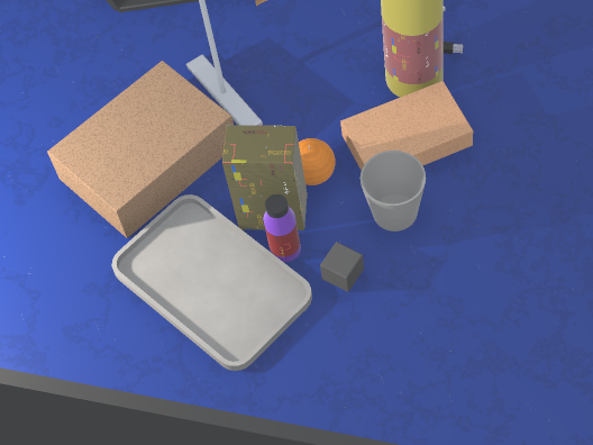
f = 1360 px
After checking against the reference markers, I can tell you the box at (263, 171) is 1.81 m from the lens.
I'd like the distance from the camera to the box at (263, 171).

1.81 m

